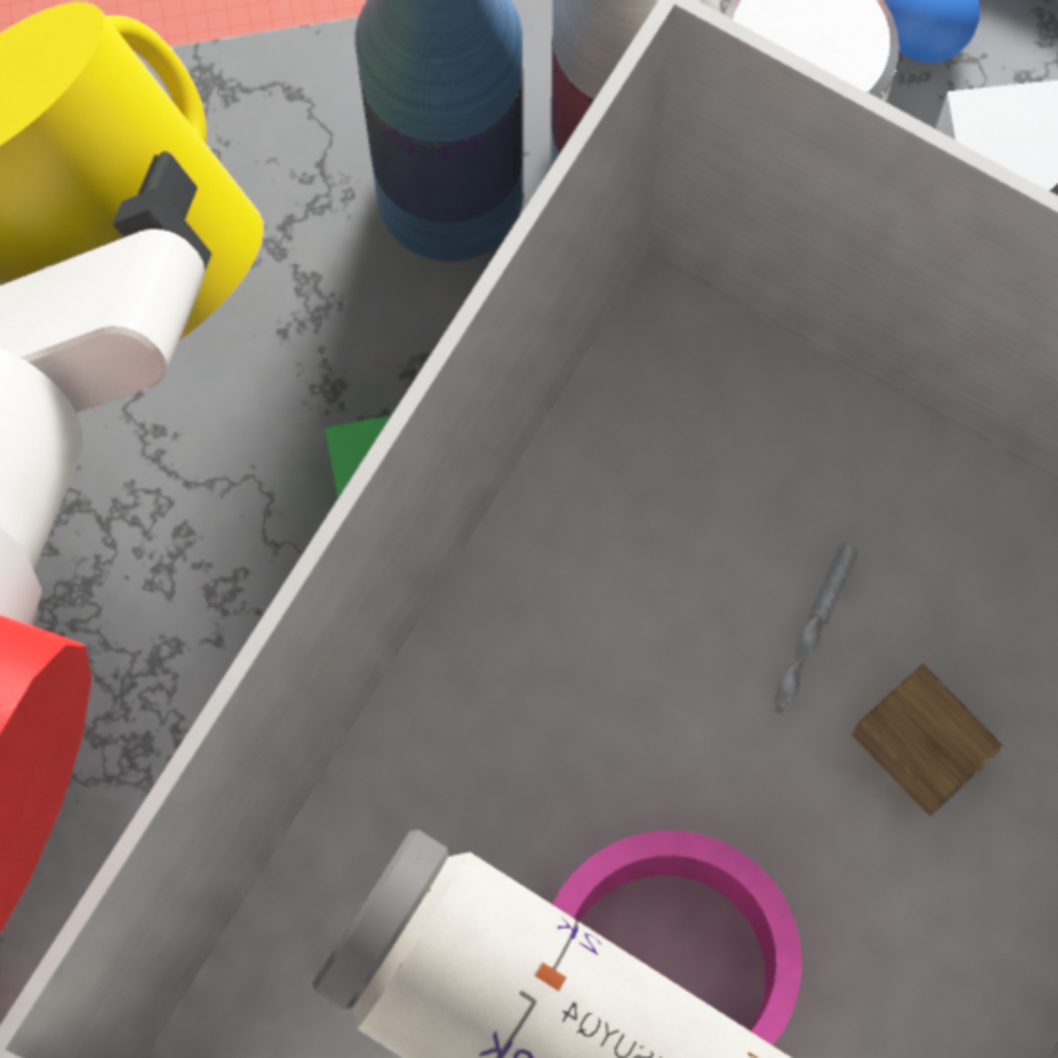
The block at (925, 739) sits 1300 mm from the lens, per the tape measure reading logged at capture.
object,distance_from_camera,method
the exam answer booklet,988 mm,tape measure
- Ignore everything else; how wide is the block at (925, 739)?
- 56 mm
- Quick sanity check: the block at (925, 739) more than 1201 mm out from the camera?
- yes
